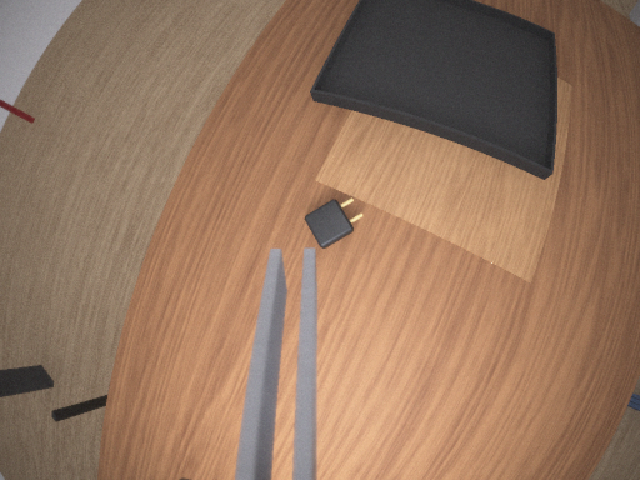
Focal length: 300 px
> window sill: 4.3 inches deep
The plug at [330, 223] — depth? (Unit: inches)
12
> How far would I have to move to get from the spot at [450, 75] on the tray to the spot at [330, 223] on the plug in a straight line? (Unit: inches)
9.6
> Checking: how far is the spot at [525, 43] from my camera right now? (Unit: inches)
12
